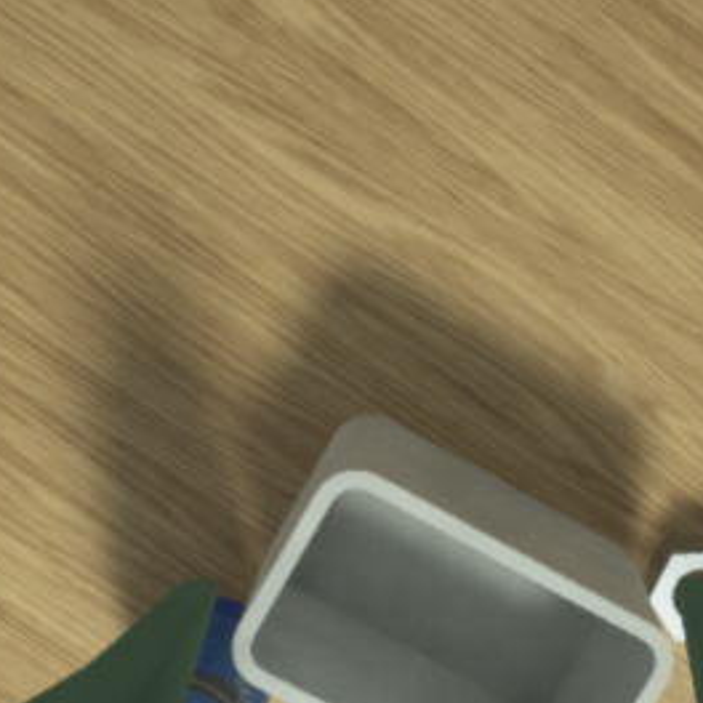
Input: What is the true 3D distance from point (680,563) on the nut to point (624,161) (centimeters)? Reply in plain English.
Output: I'd say 17.7 centimetres.
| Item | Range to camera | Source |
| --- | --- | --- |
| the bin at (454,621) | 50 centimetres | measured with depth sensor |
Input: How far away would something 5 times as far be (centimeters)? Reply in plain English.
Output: It works out to 250 centimetres.
